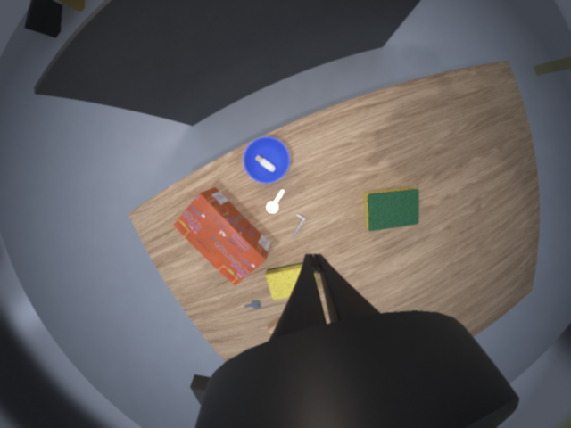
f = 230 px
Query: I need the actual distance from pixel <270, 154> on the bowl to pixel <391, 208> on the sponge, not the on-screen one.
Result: 237 mm
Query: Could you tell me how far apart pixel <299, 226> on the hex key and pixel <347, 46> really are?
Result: 895 mm
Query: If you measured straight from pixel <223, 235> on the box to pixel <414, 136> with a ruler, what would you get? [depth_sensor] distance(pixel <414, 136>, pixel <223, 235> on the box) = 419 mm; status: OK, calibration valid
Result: 419 mm
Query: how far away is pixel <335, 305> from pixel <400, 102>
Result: 440 mm
